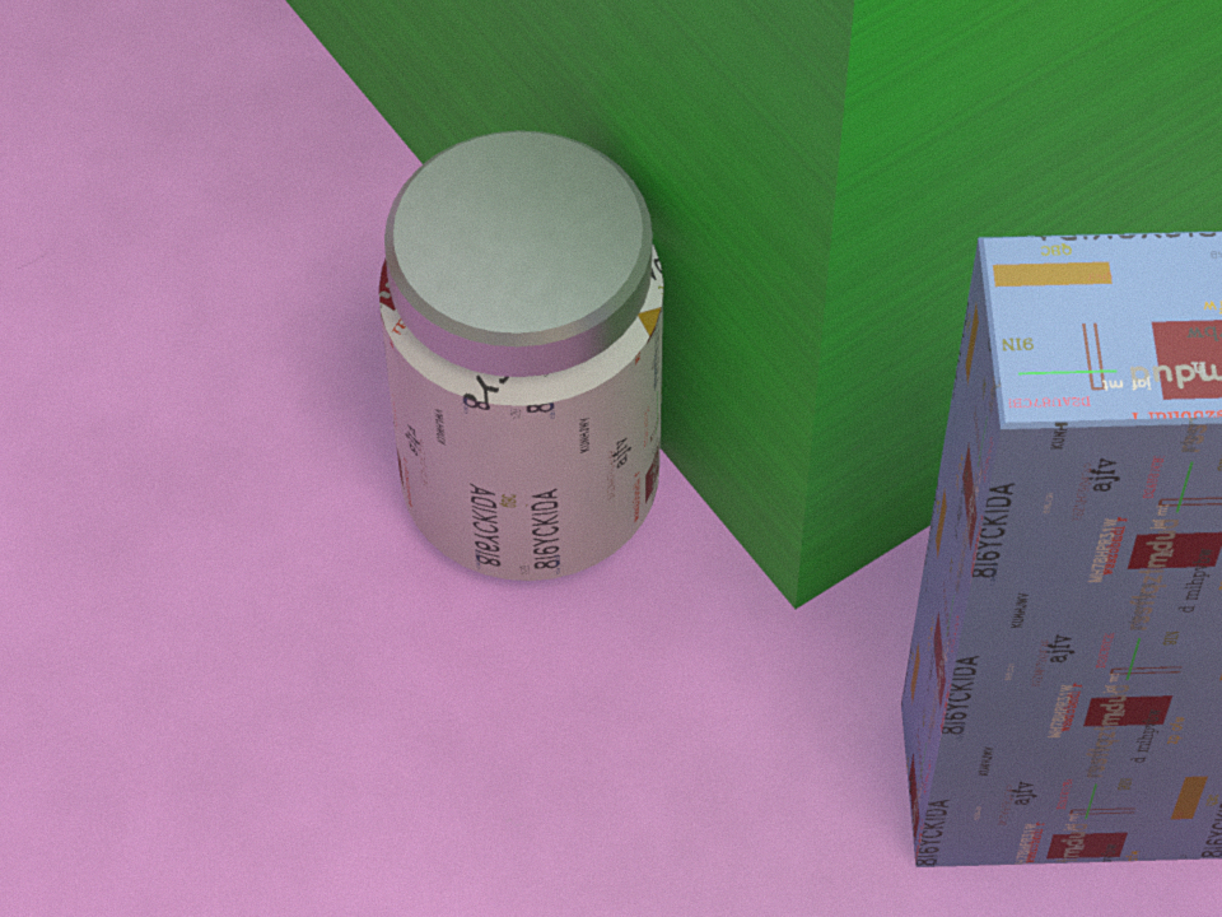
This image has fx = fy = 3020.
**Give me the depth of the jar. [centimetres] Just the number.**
61.1

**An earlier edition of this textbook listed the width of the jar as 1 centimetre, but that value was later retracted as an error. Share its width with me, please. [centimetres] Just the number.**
5.8

